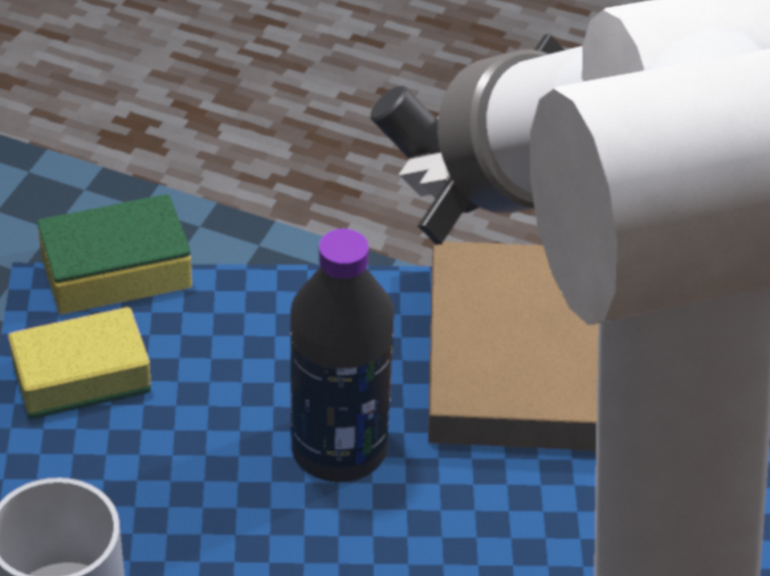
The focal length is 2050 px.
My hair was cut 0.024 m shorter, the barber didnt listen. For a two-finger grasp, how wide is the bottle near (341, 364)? about 0.06 m
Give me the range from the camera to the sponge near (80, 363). about 1.38 m
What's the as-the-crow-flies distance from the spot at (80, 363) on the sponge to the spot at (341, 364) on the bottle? about 0.21 m
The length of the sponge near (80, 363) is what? about 0.09 m
